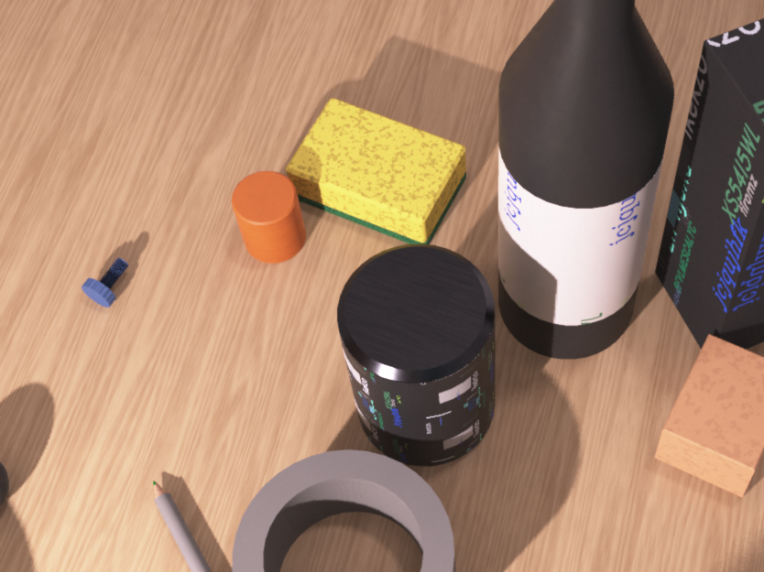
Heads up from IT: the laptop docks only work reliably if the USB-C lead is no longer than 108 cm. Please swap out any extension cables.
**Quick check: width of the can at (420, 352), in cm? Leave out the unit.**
7

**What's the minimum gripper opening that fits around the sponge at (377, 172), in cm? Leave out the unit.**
6

